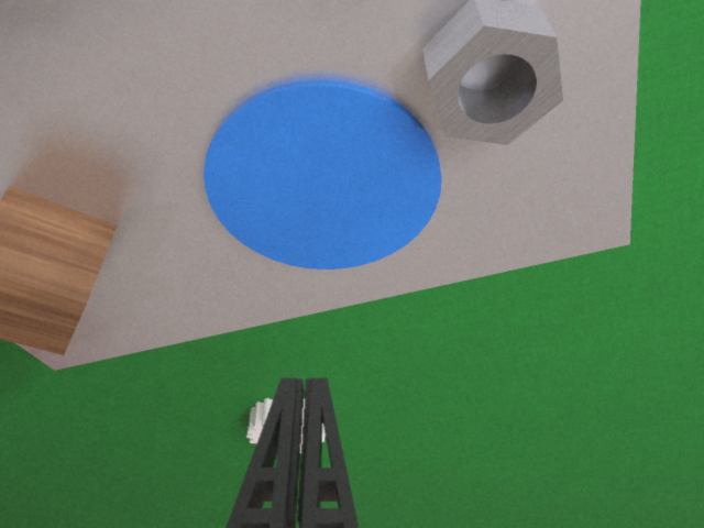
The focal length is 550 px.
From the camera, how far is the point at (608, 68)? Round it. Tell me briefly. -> It's 19 cm away.
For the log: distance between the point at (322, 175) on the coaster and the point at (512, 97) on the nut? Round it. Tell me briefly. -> It comes to 8 cm.
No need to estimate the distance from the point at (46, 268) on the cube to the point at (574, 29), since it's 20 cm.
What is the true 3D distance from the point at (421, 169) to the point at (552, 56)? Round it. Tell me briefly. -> I get 6 cm.
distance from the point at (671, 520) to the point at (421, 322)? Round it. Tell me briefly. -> It comes to 44 cm.
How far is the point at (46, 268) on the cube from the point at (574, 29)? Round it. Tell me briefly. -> The answer is 20 cm.
